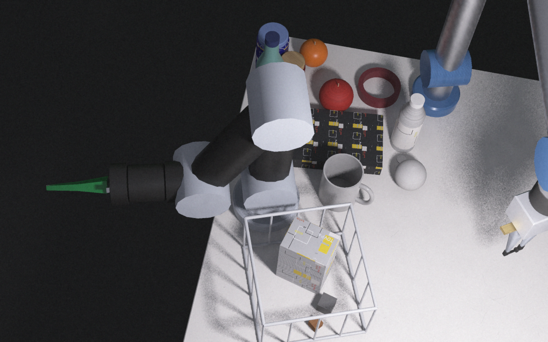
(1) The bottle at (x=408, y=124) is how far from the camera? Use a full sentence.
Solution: The camera sees the bottle at (x=408, y=124) at a depth of 1.7 meters.
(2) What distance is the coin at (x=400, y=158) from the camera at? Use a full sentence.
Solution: The coin at (x=400, y=158) is at a depth of 1.79 meters.
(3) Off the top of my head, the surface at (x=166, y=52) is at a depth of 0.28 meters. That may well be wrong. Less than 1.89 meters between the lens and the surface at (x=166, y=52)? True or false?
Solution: False.
